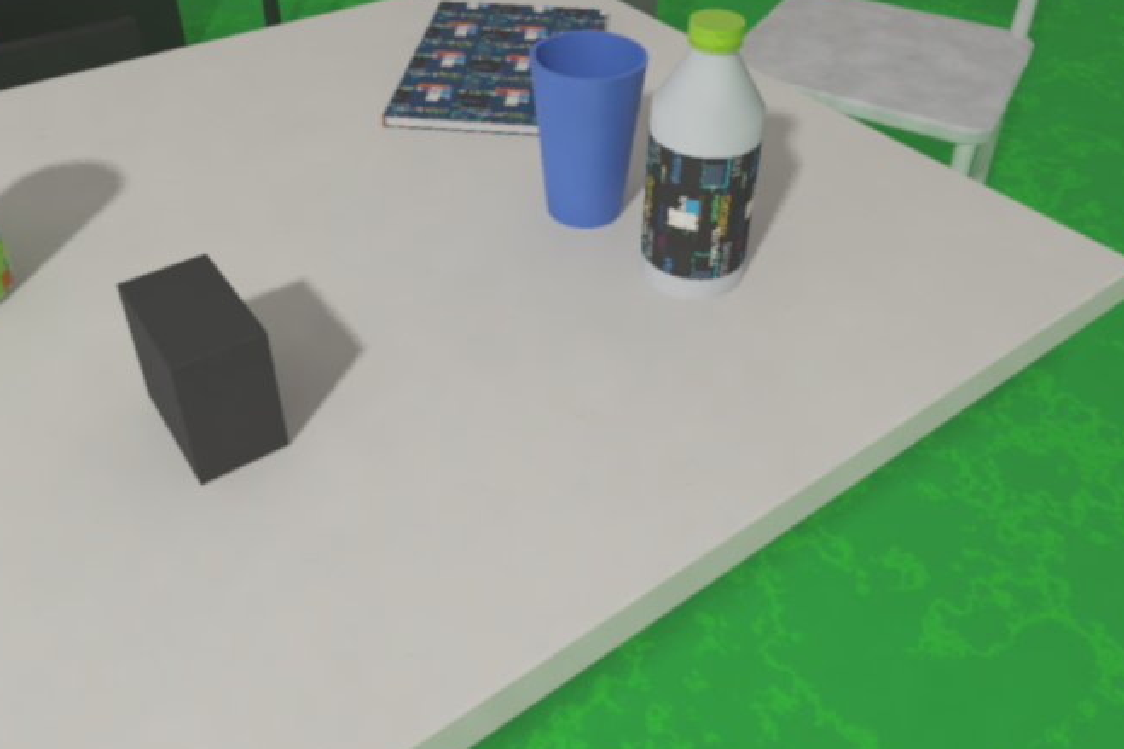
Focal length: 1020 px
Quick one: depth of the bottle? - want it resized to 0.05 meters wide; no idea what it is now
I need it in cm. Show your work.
Actual span ≈ 6.2 cm
Endpoints: (649, 147), (757, 161)
Span in the image = √((757 - 649)² + (161 - 147)²) = 109 px
Depth = focal length × actual span / span in the image = 1020 × 6.2 / 109 = 58.0 cm
